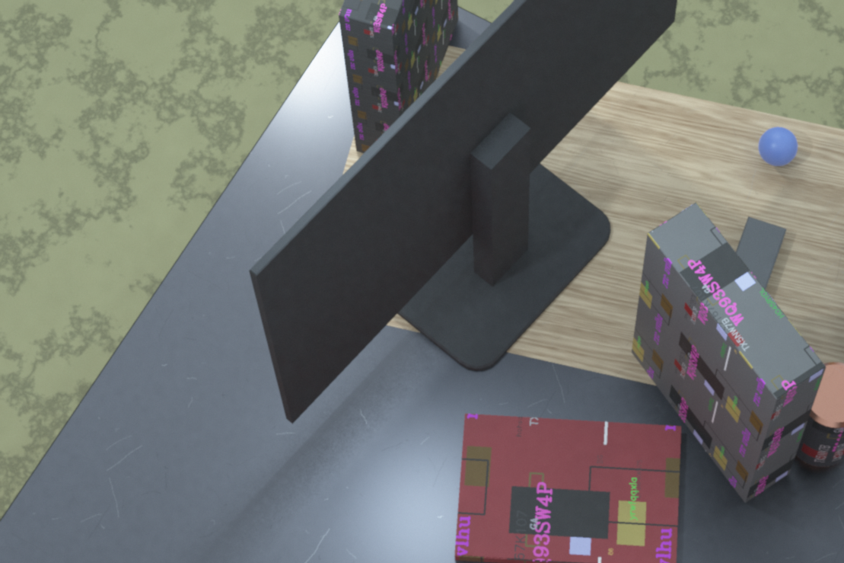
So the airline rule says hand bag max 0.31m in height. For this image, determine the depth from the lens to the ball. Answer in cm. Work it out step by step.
Physical span ~ 3.9 cm
Opposite edges: (758, 146), (797, 146)
Span in the image = 797 - 758 = 39 px
Focal length ~ 2360 px
Distance = focal length * physical span / span in the image = 2360 * 3.9 / 39 = 236.0 cm
